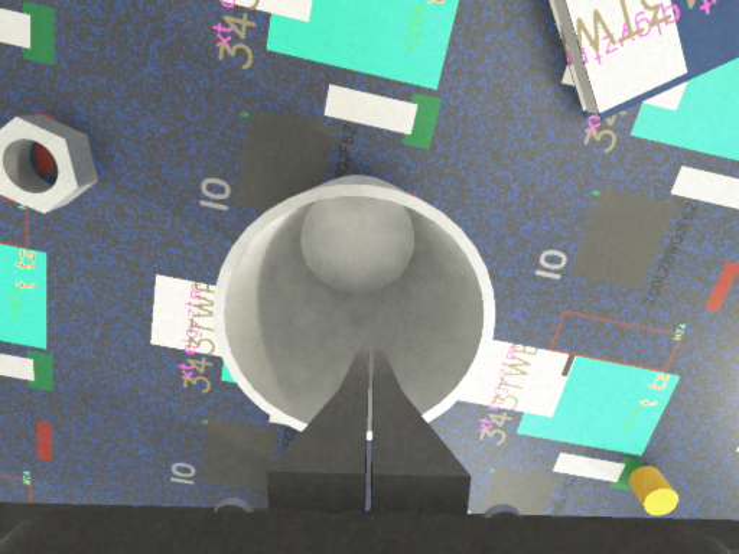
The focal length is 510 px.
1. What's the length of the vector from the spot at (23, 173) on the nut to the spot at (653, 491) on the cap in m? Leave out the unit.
0.325
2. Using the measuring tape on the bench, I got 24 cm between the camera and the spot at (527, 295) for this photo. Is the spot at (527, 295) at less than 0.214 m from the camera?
No
